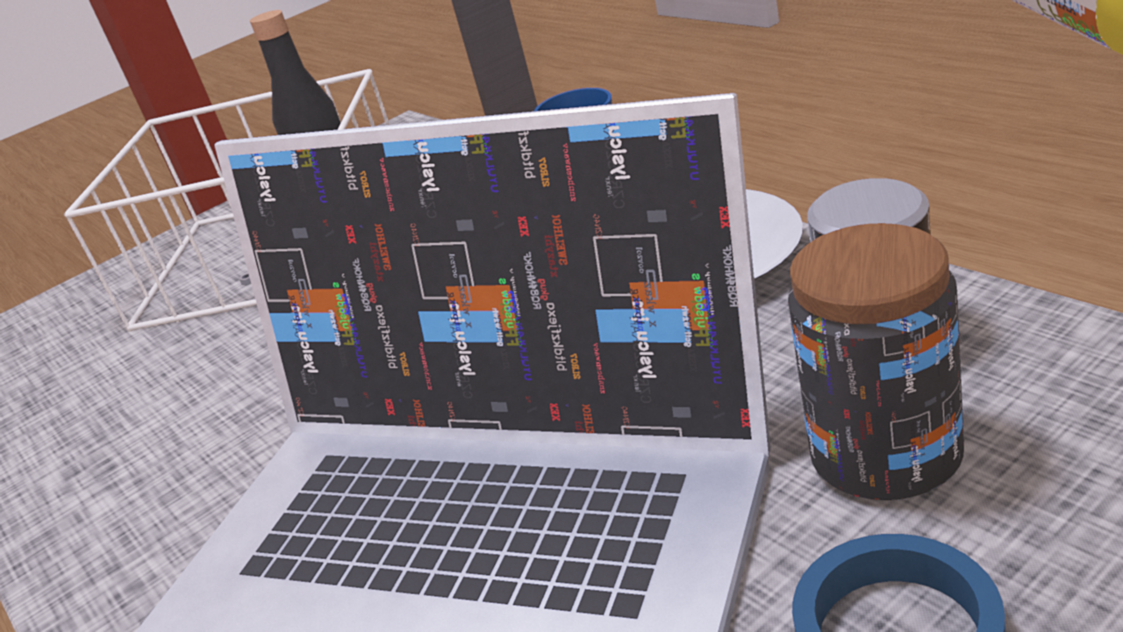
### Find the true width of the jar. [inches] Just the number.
3.3

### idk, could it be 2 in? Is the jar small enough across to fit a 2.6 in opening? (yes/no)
No

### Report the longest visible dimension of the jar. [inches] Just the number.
6.1

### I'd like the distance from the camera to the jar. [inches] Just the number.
21.3

